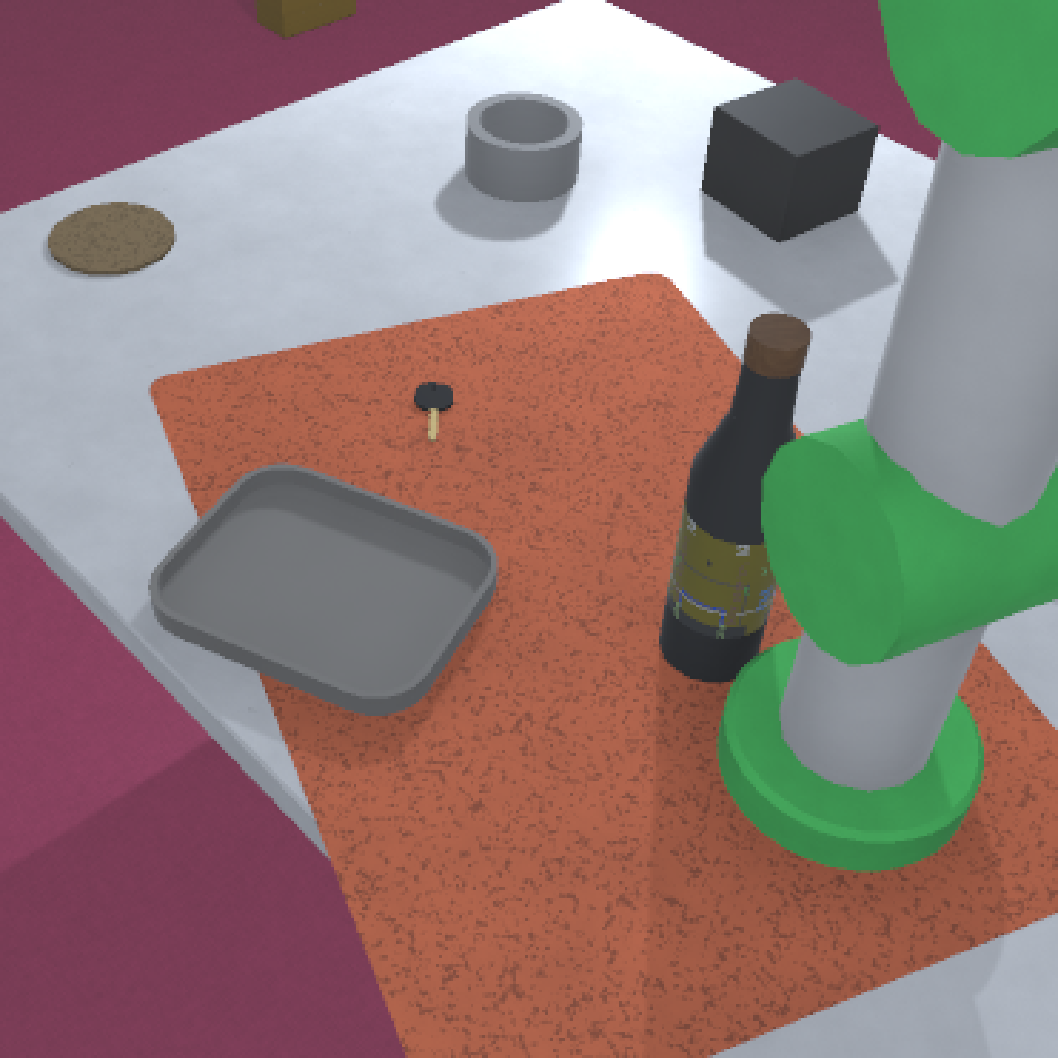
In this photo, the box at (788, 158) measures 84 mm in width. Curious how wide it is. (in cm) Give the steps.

Physical span ~ 8.4 cm (your figure)
So the width is 8.4 cm.
